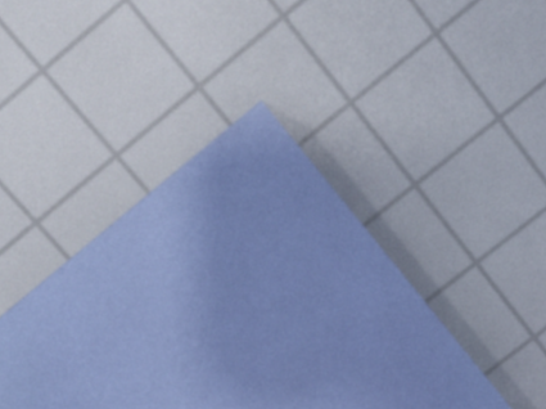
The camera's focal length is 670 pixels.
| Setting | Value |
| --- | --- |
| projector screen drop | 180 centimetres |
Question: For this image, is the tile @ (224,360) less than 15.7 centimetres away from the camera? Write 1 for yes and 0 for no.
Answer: 1

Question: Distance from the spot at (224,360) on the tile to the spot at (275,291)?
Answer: 1.4 centimetres

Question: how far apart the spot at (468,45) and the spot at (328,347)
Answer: 5.4 centimetres

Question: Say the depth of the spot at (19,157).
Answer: 10.8 centimetres

